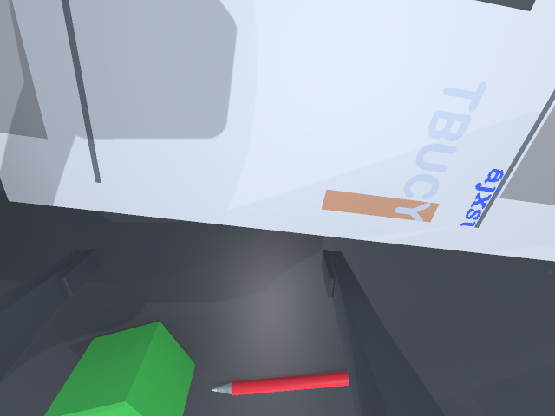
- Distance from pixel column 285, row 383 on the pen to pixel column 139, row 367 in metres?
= 0.09
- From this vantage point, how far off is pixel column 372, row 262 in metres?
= 0.131
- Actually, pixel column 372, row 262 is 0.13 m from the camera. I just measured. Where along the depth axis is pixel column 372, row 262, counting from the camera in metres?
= 0.13
